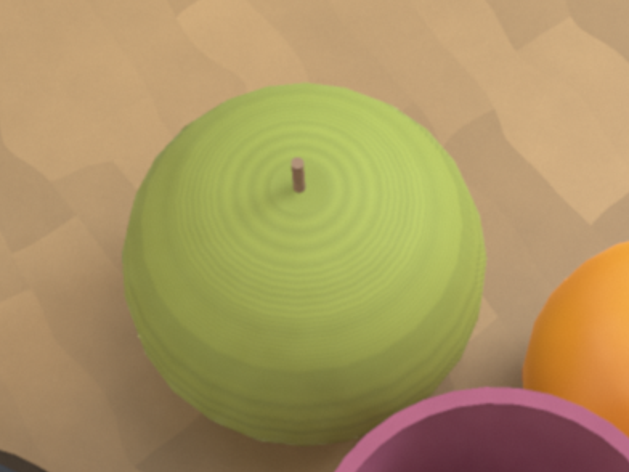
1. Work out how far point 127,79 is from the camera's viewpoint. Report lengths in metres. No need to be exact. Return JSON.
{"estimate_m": 0.41}
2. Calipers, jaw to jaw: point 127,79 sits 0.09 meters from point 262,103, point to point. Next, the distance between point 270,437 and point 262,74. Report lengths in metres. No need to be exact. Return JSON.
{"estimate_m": 0.11}
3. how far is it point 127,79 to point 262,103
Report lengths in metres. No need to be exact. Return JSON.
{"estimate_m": 0.09}
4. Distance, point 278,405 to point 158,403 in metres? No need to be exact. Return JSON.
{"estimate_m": 0.06}
